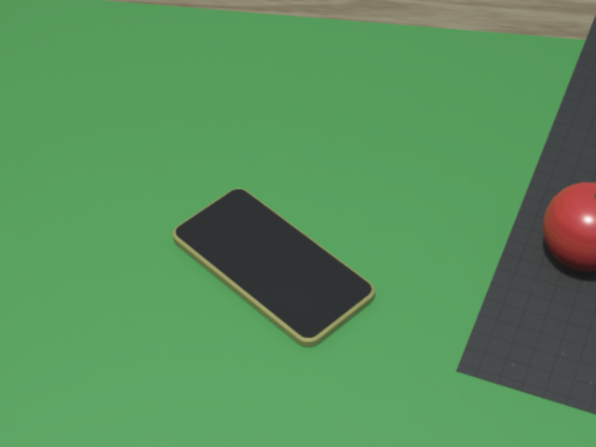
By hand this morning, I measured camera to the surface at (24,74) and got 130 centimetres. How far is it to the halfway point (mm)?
650 millimetres.
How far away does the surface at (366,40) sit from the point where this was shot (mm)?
1333 millimetres.
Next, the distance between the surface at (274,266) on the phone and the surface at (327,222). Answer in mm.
79 millimetres.
